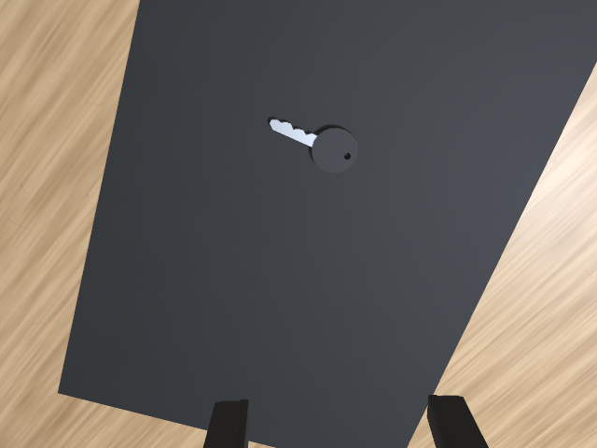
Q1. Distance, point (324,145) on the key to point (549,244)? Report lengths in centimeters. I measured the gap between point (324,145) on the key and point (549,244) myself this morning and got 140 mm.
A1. 14 centimetres

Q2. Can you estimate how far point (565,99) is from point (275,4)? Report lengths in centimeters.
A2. 15.4 centimetres

